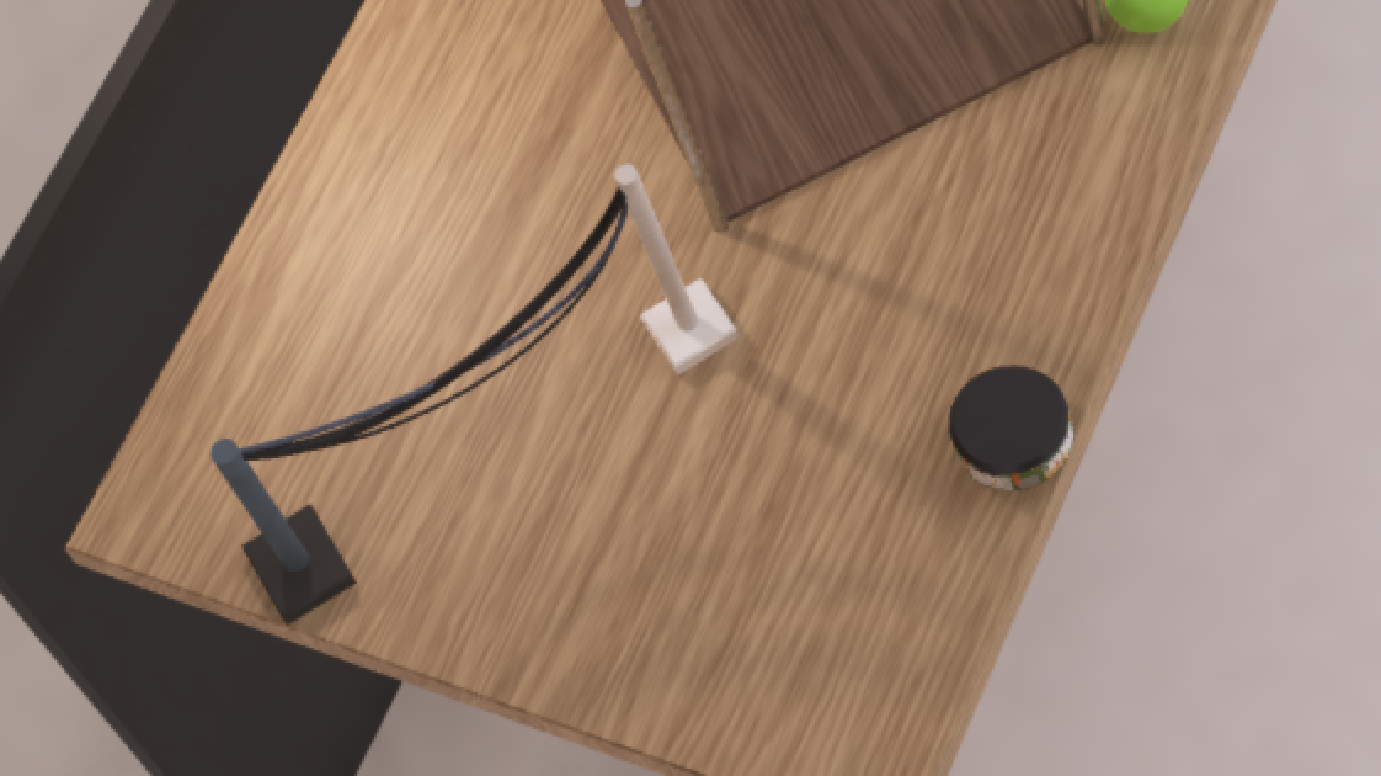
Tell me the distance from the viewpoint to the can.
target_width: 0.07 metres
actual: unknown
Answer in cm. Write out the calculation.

Physical size ~ 8.4 cm
Edges: (953, 447), (1068, 408)
Apparent size = sqrt((1068 - 953)**2 + (447 - 408)**2) = 121 px
Focal length ~ 3940 px
Distance = focal length * physical size / apparent size = 3940 * 8.4 / 121 = 273.5 cm
